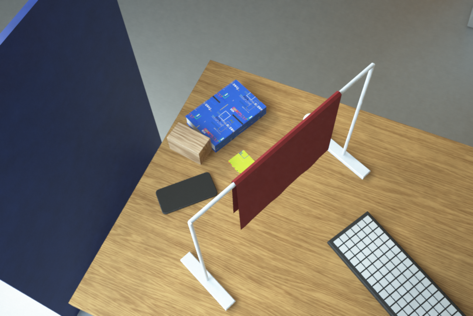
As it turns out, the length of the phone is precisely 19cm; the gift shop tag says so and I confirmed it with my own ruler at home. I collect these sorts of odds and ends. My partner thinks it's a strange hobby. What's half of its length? 9.5cm
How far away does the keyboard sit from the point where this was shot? about 149cm
